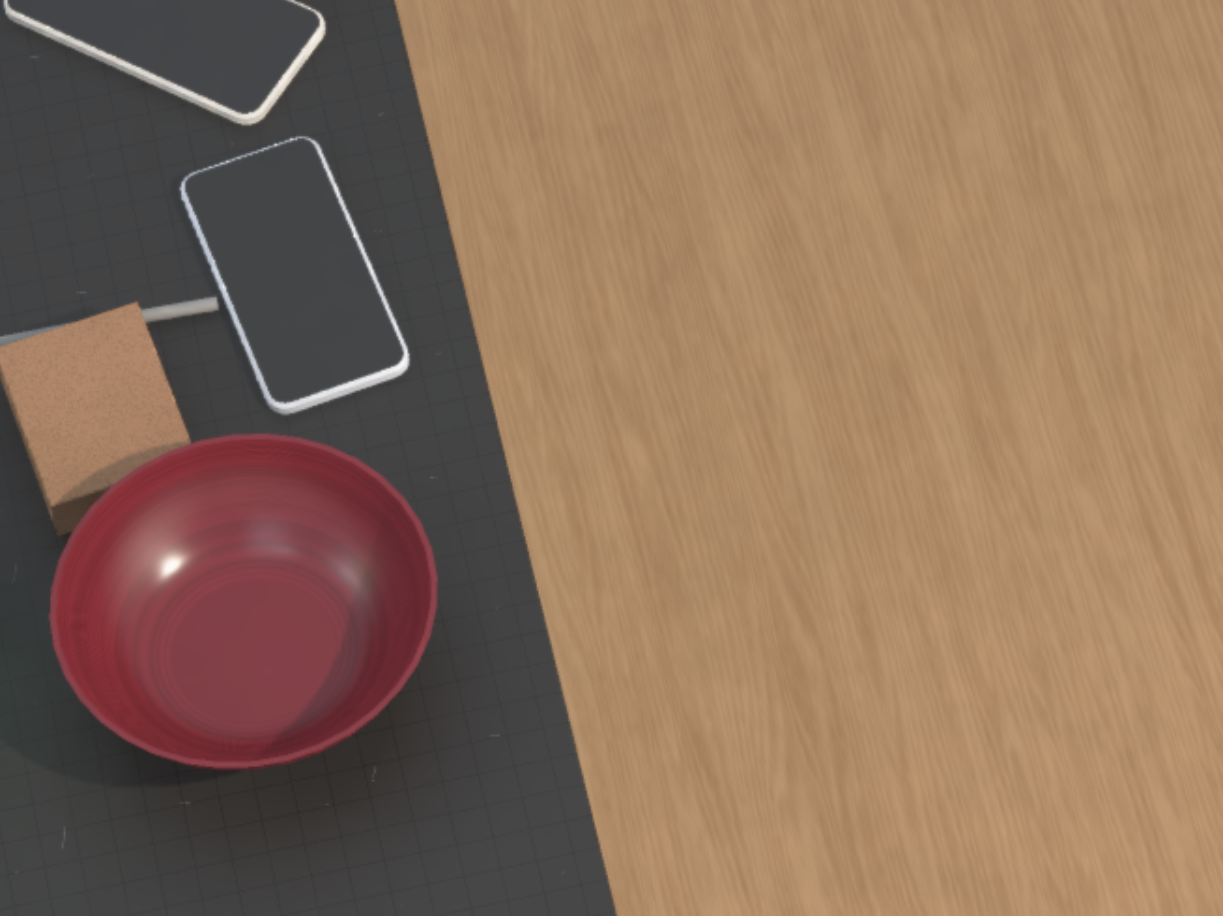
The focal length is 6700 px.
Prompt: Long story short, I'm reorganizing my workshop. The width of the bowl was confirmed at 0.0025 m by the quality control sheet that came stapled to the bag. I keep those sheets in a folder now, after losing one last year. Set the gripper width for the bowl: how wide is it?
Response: About 0.19 m, going by the photo. Is 0.0025 m a typo?

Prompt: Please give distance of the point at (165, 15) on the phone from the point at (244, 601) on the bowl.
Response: approximately 0.36 m

